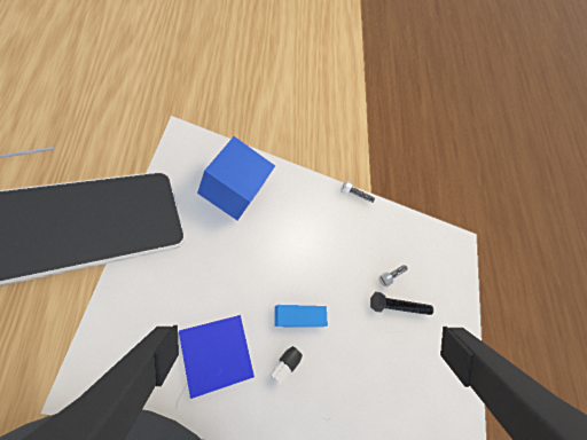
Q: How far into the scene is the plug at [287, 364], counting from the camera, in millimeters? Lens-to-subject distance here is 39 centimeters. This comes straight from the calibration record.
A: 390
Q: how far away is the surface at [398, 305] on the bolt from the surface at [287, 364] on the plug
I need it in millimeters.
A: 172
